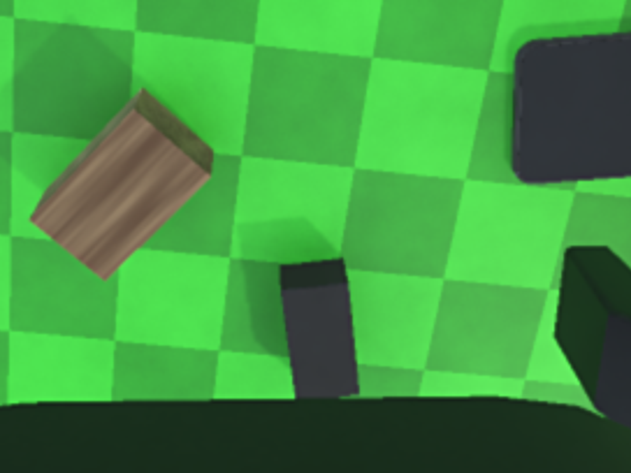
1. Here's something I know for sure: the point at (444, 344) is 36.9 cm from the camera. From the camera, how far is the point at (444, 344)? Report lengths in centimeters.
36.9 cm
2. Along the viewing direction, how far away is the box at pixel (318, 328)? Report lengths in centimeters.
33.8 cm
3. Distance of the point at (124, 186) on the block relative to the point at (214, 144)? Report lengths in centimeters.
4 cm
